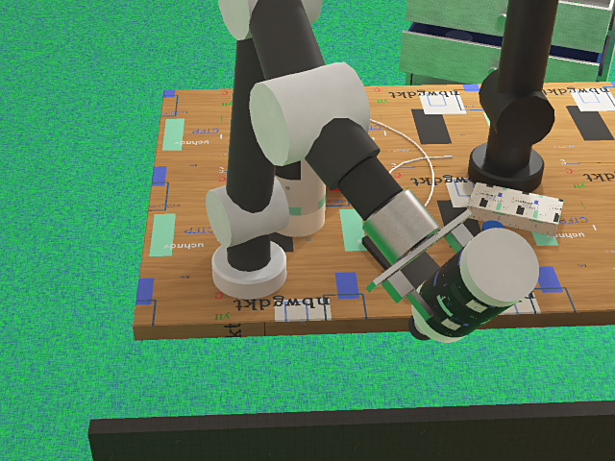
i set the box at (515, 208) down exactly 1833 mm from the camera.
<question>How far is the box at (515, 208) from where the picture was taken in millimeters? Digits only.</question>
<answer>1833</answer>
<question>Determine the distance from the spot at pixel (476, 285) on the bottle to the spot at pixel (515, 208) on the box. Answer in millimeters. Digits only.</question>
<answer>900</answer>
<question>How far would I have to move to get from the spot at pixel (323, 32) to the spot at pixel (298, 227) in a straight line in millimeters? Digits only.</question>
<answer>3368</answer>
